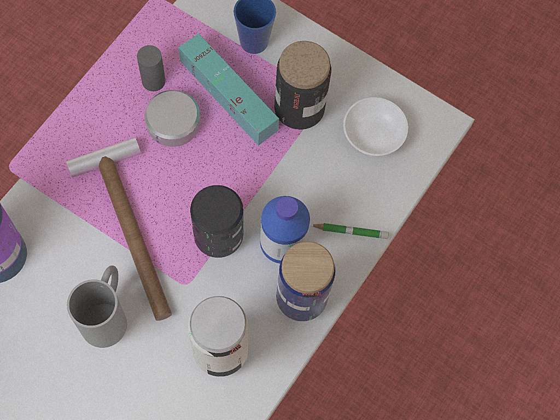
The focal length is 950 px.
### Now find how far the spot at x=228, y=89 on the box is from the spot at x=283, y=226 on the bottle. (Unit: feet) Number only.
0.9

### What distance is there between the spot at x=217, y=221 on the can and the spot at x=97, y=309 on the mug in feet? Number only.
0.7

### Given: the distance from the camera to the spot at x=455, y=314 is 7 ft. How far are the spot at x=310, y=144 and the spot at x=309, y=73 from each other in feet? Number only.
0.5

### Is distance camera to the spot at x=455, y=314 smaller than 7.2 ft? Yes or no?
Yes

